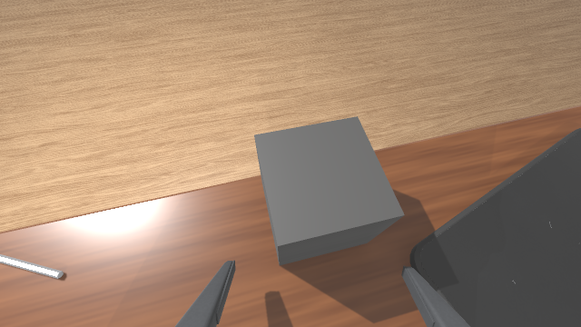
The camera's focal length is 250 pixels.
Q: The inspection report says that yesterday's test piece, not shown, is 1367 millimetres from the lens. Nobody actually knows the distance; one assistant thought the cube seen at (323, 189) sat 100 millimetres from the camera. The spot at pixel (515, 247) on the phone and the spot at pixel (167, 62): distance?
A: 1638 millimetres
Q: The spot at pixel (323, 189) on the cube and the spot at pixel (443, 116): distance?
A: 1424 millimetres
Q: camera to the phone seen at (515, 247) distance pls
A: 118 millimetres
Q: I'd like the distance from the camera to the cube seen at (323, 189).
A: 90 millimetres
